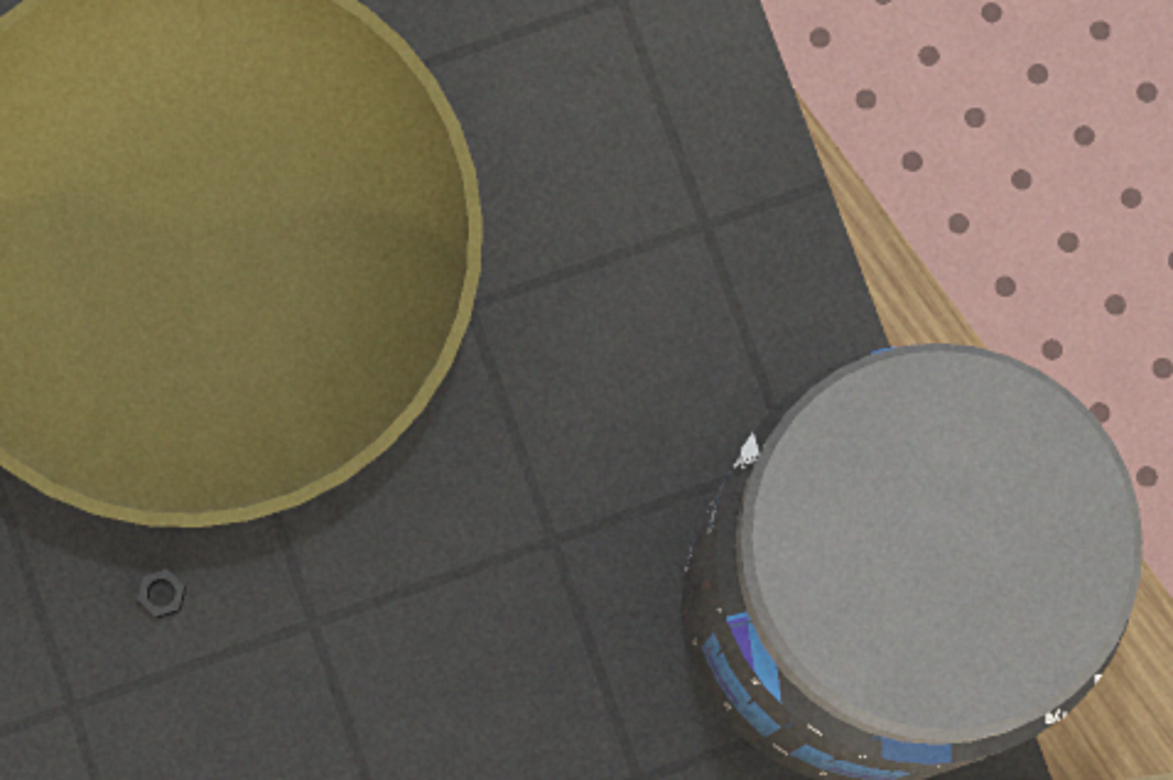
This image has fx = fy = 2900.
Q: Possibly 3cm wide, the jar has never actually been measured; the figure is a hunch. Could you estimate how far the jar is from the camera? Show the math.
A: True span ~ 8.2 cm
Edges: (727, 475), (1104, 664)
Span in the image = sqrt((1104 - 727)**2 + (664 - 475)**2) = 422 px
Distance = focal length * true span / span in the image = 2900 * 8.2 / 422 = 56.4 cm
